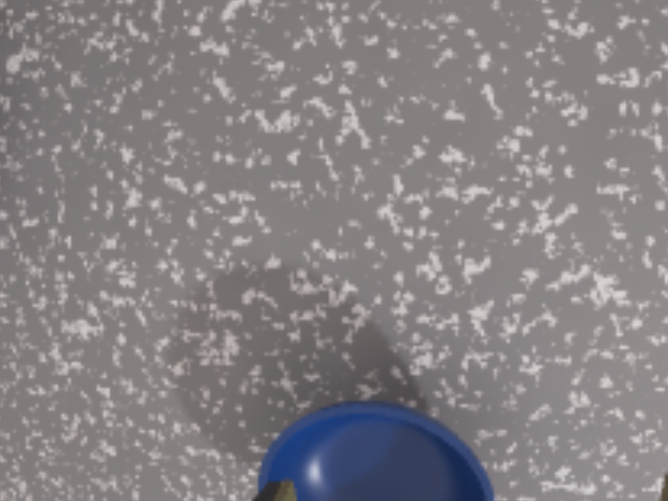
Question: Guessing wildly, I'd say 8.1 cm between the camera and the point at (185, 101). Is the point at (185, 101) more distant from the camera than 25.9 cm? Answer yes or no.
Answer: No.

